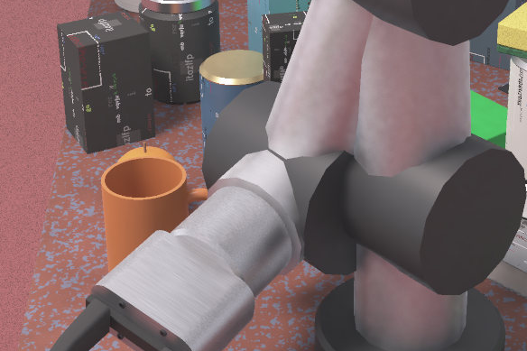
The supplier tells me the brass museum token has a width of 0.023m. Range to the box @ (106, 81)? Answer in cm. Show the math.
Real span ≈ 9.4 cm
Opposite edges: (62, 86), (151, 78)
Span in the image = √((151 - 62)² + (86 - 78)²) = 89 px
Focal length ≈ 1220 px
Depth = focal length × real span / span in the image = 1220 × 9.4 / 89 = 128.9 cm
